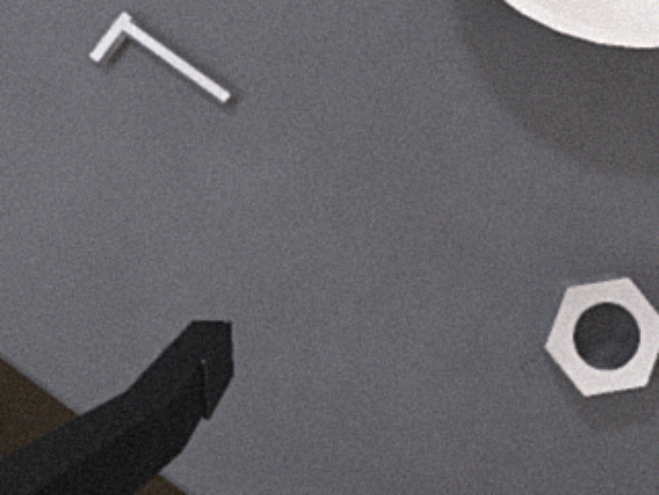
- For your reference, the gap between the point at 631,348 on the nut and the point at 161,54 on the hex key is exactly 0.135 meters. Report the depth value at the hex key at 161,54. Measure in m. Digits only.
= 0.215
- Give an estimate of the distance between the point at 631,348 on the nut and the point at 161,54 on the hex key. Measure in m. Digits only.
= 0.135
